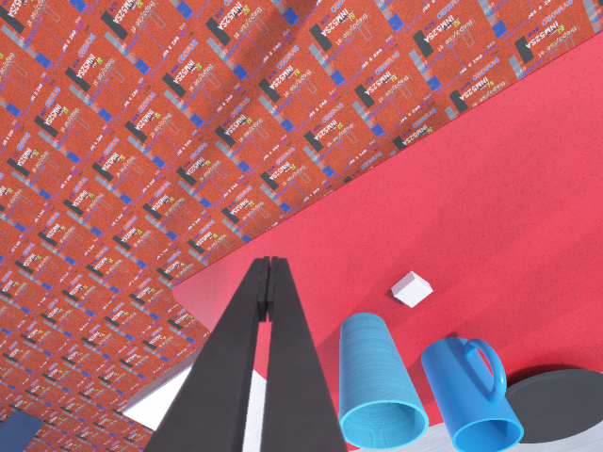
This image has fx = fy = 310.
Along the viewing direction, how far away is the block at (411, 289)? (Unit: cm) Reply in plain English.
The depth is 30.4 centimetres.
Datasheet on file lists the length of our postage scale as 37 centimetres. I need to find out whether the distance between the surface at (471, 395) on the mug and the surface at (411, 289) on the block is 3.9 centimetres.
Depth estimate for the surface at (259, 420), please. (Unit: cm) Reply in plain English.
Maybe 44.9 centimetres.
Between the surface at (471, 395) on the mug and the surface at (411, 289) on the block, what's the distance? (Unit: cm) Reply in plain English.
Estimated: 11.7 centimetres.
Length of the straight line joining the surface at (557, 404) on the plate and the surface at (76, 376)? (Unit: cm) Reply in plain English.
About 232.6 centimetres.
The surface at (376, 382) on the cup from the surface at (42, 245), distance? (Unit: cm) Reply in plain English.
Roughly 169 centimetres.
